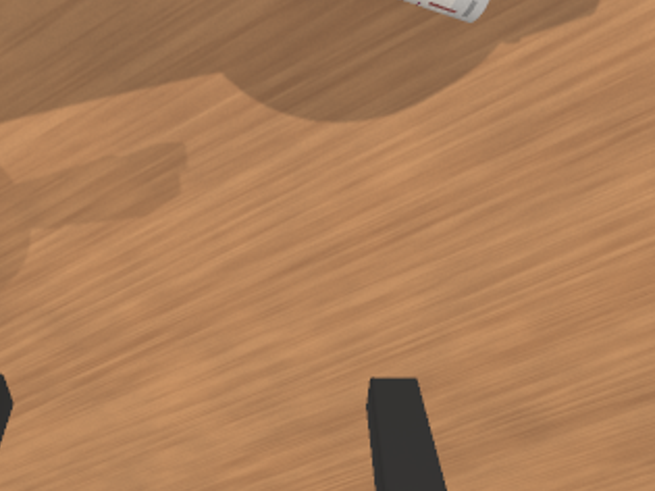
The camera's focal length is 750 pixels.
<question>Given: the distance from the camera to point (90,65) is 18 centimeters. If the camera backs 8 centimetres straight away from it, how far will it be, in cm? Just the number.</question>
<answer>26</answer>
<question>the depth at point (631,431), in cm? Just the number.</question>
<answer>30.1</answer>
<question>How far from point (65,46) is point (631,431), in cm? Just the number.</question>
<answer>24.8</answer>
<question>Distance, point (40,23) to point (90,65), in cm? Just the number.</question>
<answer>1.5</answer>
